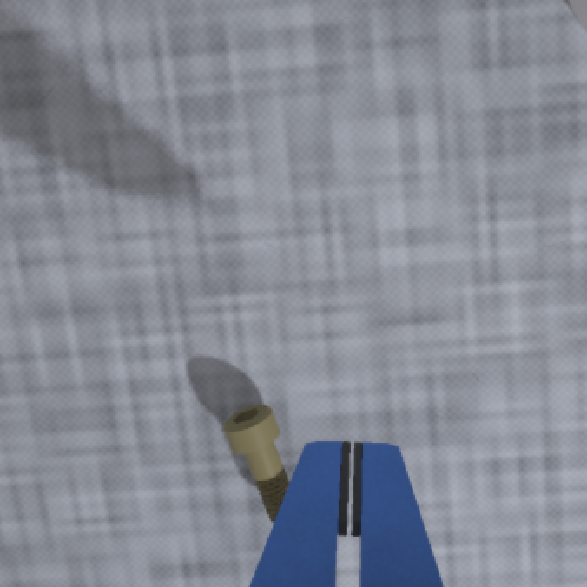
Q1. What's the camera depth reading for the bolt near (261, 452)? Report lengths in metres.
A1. approximately 0.178 meters

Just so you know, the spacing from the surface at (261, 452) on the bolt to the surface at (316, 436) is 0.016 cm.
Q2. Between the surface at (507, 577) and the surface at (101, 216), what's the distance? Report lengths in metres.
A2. approximately 0.137 meters

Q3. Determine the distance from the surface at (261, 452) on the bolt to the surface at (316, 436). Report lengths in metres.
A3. 0.016 cm can't be right. It looks like about 0.016 meters.

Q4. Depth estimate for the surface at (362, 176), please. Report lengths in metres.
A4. approximately 0.167 meters

